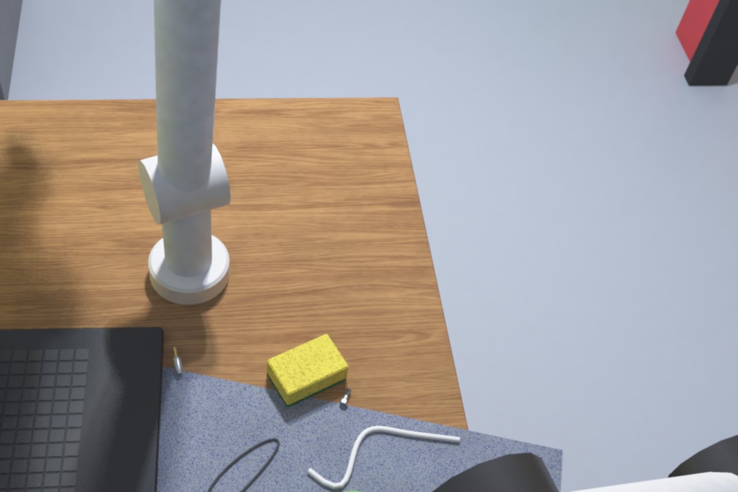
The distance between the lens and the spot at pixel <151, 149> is 147.9cm.
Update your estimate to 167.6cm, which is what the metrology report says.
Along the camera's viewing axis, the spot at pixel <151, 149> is 167.6cm out.
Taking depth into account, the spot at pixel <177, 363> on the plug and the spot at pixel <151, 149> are 44.8cm apart.
